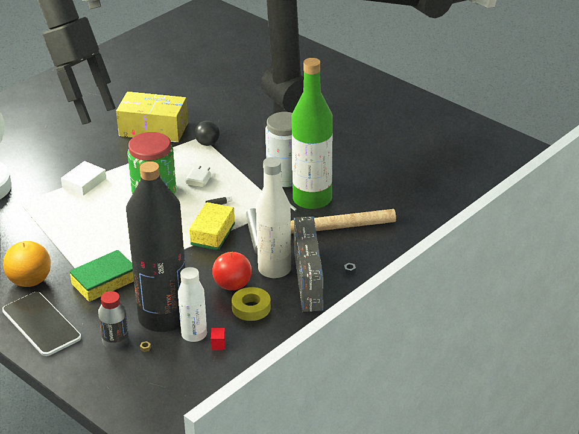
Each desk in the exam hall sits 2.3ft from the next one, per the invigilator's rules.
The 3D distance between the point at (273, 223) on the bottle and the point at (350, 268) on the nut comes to 0.6ft.
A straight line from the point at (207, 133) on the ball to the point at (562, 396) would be 3.2ft long.
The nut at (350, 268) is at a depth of 7.5ft.
